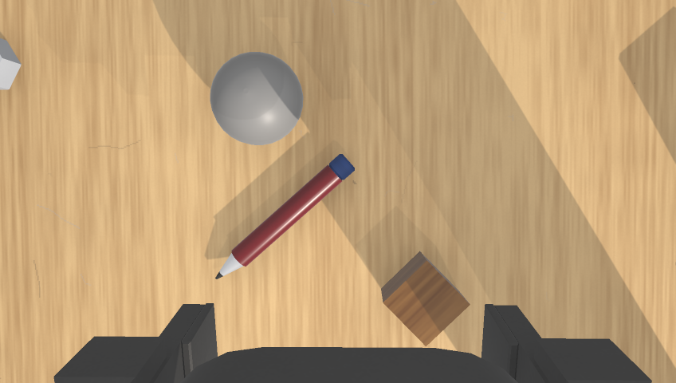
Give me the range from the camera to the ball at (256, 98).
The range from the camera to the ball at (256, 98) is 201 millimetres.
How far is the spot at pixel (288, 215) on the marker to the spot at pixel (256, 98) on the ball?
The spot at pixel (288, 215) on the marker and the spot at pixel (256, 98) on the ball are 61 millimetres apart.
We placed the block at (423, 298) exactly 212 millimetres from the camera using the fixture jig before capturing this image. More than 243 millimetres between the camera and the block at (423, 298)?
No.
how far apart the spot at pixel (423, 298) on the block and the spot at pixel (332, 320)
A string stretched from the spot at pixel (423, 298) on the block to the spot at pixel (332, 320) would measure 54 millimetres.
